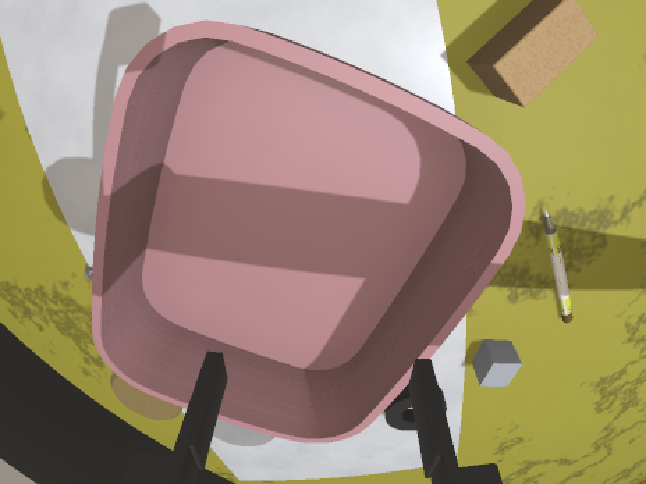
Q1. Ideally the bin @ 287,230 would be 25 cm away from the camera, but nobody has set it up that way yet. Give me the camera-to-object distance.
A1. 27.9 cm.

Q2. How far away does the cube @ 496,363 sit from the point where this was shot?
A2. 30.9 cm.

